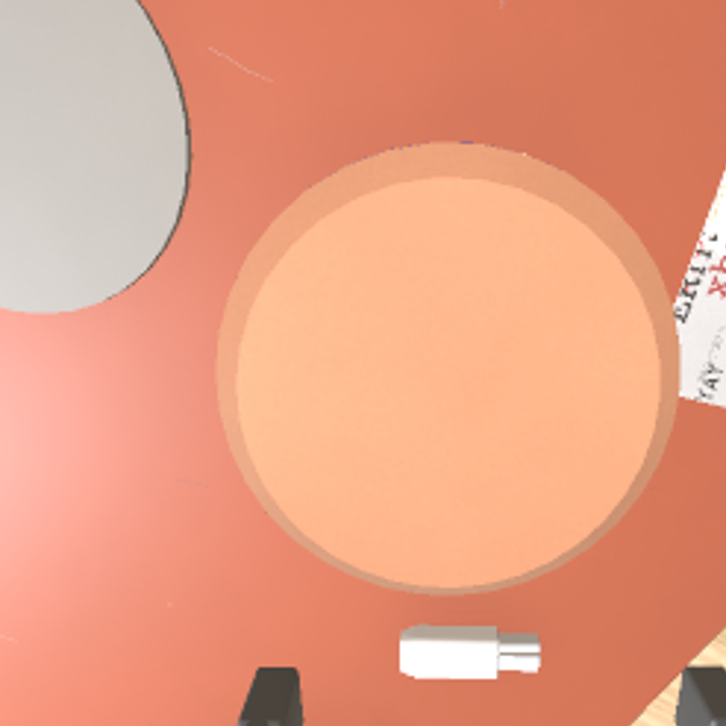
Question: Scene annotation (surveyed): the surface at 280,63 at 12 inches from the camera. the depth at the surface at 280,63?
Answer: 12 inches

